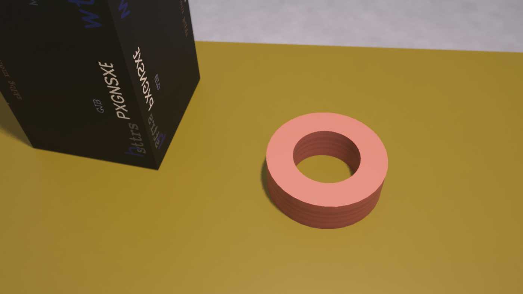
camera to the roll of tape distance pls 217 mm.
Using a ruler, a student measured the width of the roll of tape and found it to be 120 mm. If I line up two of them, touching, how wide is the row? 240 mm.
